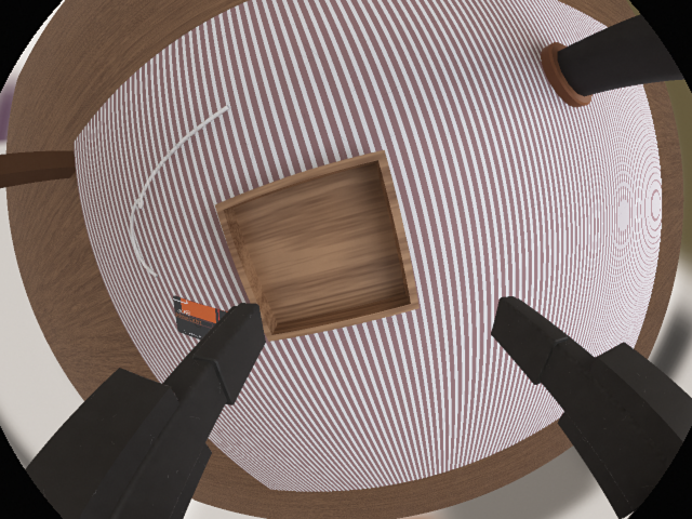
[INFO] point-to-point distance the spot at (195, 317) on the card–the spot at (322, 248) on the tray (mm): 179
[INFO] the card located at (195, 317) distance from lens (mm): 240
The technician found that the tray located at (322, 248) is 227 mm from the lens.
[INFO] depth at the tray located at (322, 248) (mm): 227
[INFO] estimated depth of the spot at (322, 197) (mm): 213
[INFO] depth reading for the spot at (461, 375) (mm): 279
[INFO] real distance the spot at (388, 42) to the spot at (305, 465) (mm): 684
